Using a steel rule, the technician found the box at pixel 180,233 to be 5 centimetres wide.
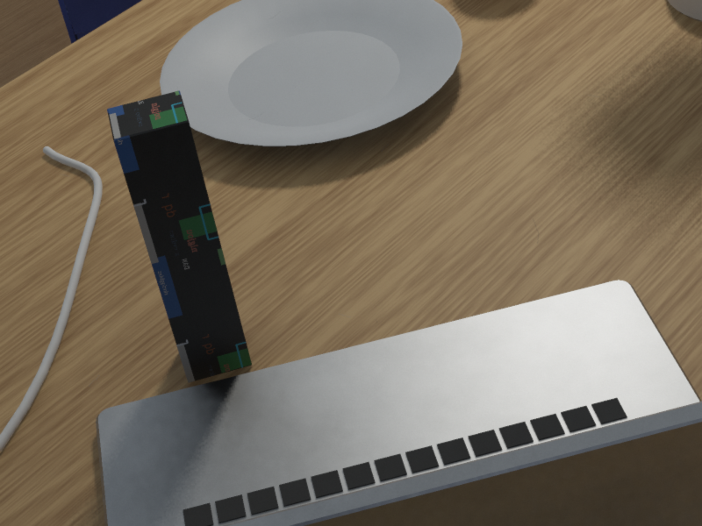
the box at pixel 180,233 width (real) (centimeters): 5
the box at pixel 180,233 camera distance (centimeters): 89.7
